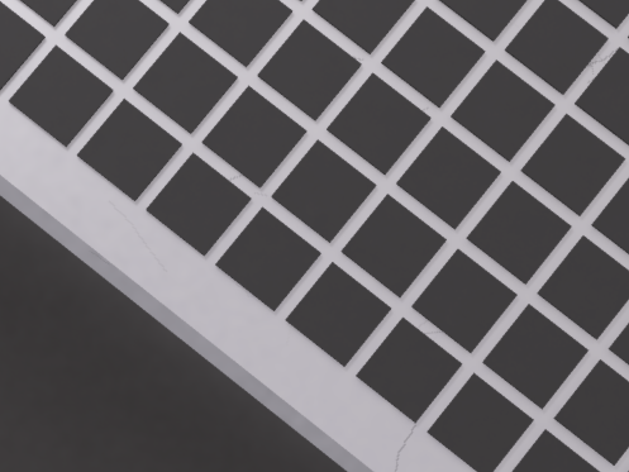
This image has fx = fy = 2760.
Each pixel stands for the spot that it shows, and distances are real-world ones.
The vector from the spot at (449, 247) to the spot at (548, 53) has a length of 4.8 cm.
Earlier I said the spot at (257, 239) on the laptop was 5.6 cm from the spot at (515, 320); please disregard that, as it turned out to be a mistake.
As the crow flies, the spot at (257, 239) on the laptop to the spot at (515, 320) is 5.7 cm.
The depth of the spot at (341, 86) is 59.4 cm.
